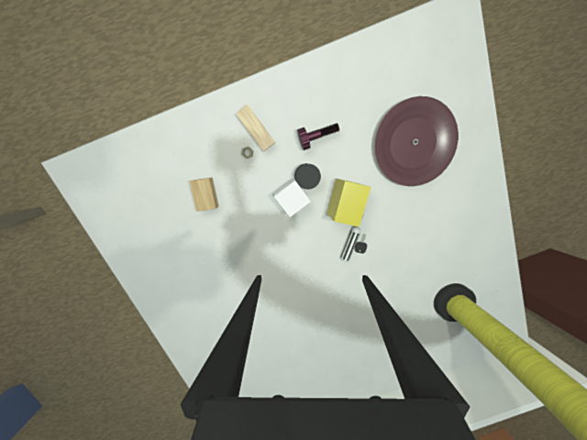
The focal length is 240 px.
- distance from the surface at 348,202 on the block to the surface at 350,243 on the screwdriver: 109 mm
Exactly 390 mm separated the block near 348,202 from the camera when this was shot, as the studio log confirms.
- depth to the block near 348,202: 390 mm
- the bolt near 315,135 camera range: 396 mm
